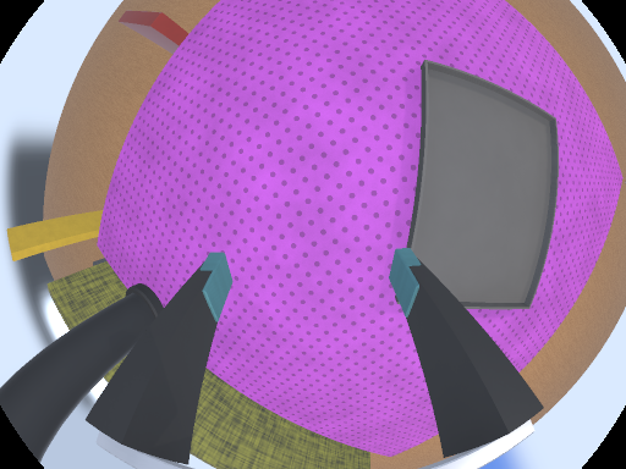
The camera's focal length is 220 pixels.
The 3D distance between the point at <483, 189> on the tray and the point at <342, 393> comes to 30.7 centimetres.
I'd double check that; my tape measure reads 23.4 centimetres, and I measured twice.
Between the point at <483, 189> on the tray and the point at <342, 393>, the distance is 23.4 centimetres.
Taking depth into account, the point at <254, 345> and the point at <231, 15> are 33.7 centimetres apart.
